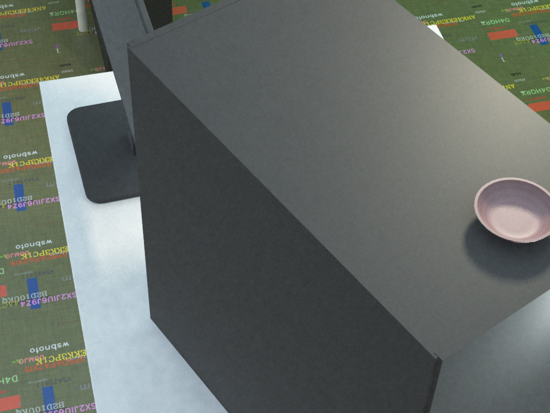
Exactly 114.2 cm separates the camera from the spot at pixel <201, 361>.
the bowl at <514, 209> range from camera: 82.6 cm
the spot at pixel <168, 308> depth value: 115.3 cm
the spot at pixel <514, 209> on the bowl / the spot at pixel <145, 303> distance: 52.3 cm
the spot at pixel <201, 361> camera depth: 114.2 cm
